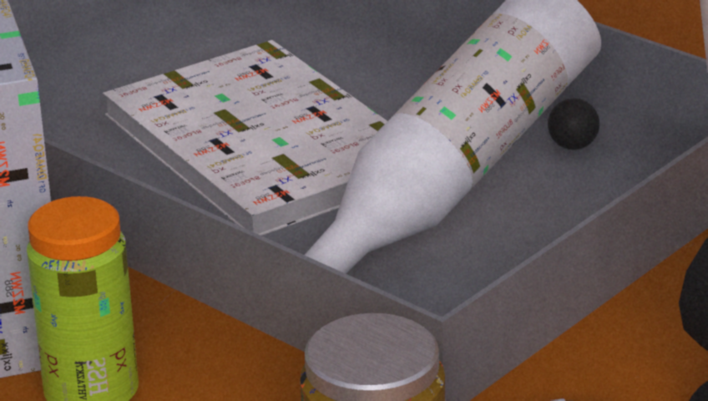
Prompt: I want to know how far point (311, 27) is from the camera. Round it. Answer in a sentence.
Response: In camera coordinates, point (311, 27) has a depth of 2 m.

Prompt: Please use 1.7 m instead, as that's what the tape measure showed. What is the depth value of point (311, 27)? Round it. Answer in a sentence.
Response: Seen from the camera, point (311, 27) lies at a depth of 1.7 m.

